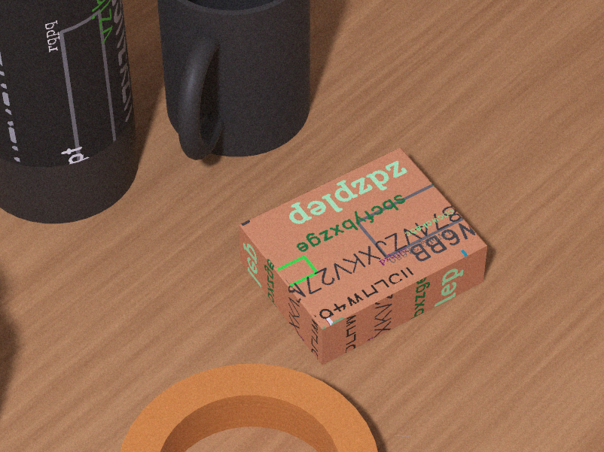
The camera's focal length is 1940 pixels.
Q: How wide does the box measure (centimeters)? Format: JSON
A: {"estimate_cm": 9.2}
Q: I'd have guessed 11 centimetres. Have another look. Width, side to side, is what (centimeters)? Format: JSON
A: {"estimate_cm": 9.2}
